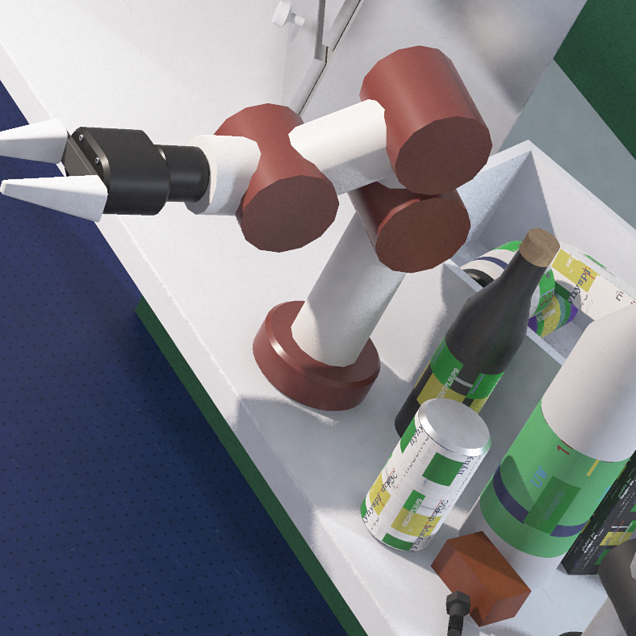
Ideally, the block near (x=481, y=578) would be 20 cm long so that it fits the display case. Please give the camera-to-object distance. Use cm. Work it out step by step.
True size ≈ 8.2 cm
Edge pixels: (449, 539), (511, 616)
Size in pixels = √((511 − 449)² + (616 − 539)²) = 99 px
Focal length ≈ 2850 px
Distance from the camera = focal length × true size / size in pixels = 2850 × 8.2 / 99 = 236.1 cm
